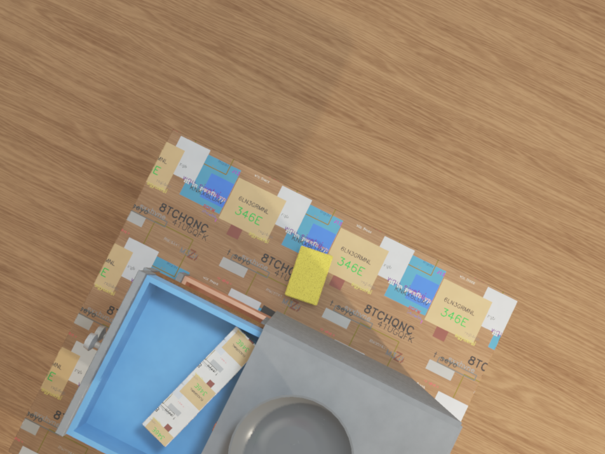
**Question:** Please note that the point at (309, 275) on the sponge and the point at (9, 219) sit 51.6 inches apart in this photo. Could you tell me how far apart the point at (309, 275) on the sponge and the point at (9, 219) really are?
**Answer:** 51.6 inches.

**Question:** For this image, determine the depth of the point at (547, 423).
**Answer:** 99.7 inches.

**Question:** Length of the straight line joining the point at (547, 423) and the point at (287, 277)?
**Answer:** 49.3 inches.

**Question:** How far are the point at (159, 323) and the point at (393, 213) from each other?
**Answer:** 54.3 inches.

